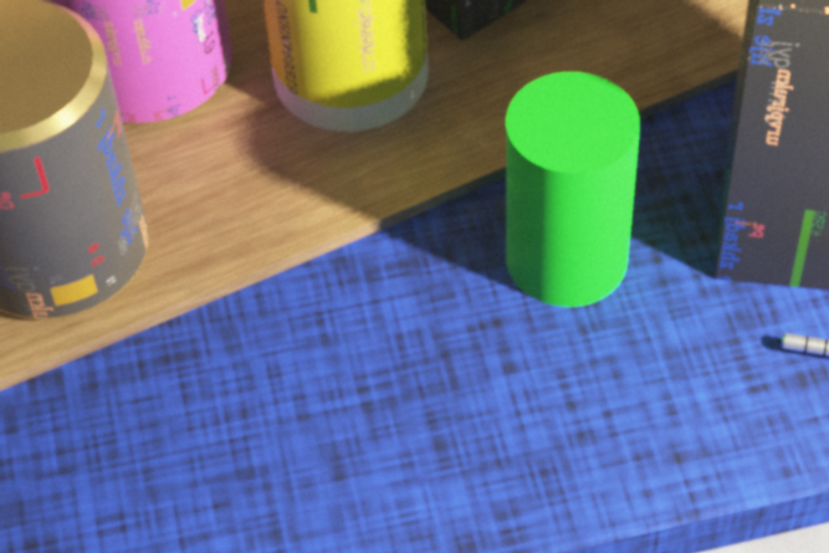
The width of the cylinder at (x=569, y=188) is 48 millimetres.
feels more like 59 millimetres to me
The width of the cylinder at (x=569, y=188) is 48 millimetres.
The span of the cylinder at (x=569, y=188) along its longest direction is 97 millimetres.
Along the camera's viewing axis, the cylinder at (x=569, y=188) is 709 millimetres out.
